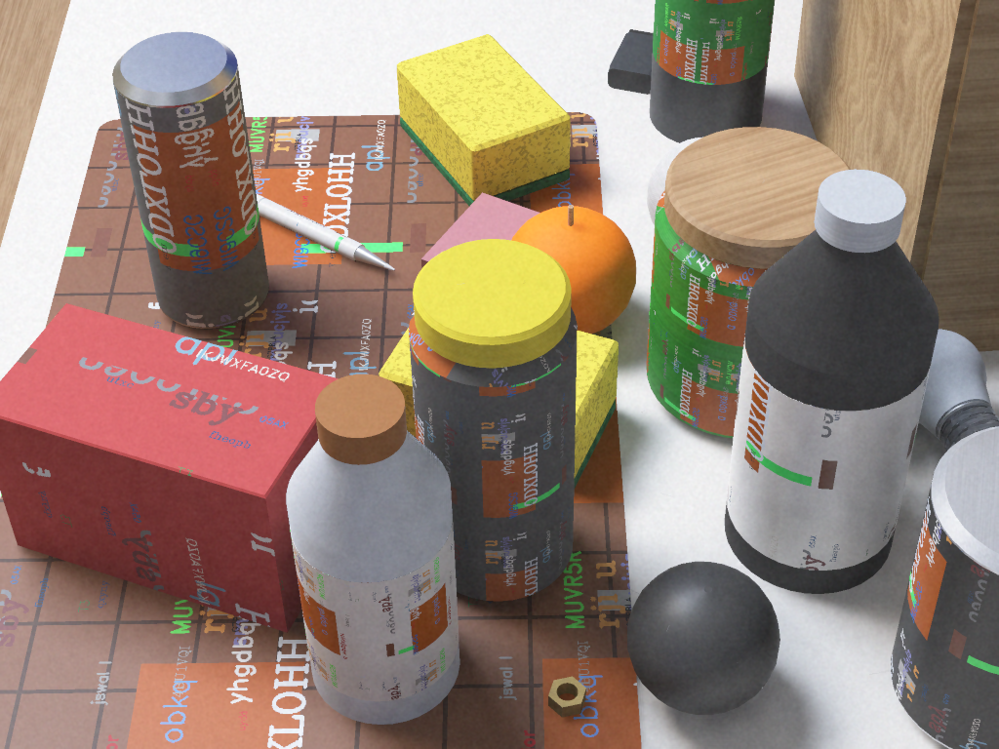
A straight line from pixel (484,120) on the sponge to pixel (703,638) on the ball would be 0.336m long.
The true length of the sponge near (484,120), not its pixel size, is 0.095m.
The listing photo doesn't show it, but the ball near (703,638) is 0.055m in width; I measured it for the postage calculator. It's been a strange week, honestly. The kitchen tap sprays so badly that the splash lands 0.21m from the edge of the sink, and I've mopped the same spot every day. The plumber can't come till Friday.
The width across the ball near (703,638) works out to 0.055m.
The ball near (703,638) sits 0.627m from the camera.
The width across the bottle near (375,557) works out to 0.056m.
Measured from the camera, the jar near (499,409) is 0.621m away.
